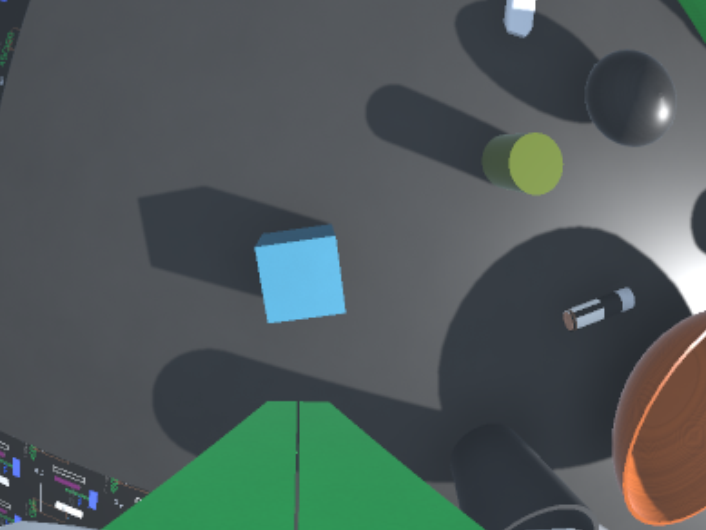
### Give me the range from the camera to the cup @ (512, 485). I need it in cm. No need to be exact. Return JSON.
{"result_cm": 24}

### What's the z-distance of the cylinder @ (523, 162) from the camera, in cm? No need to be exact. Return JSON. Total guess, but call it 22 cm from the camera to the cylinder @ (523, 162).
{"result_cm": 23}

